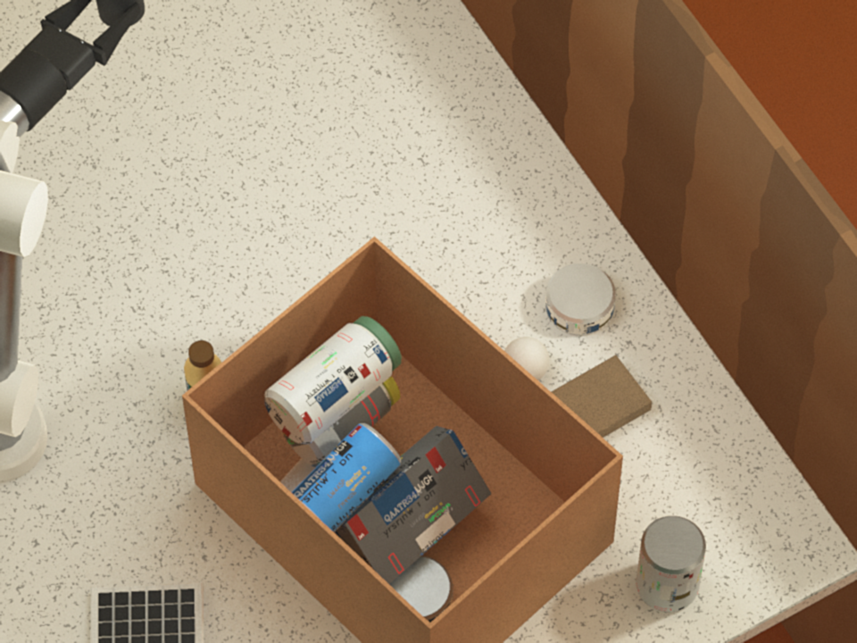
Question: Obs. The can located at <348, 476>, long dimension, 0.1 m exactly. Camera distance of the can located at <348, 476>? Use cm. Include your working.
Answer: Actual span = 10.0 cm (as stated)
Opposite edges: (312, 512), (384, 439)
Apparent span = √((384 − 312)² + (512 − 439)²) = 103 px
Focal length ≈ 3130 px
Depth = focal length × actual span / apparent span = 3130 × 10.0 / 103 = 303.9 cm
